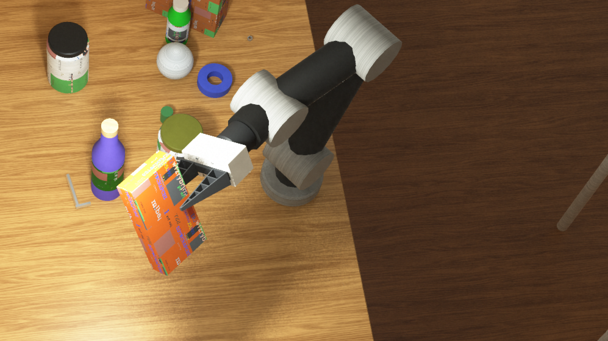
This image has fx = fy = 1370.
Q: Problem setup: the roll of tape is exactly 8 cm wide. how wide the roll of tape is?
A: 8 cm
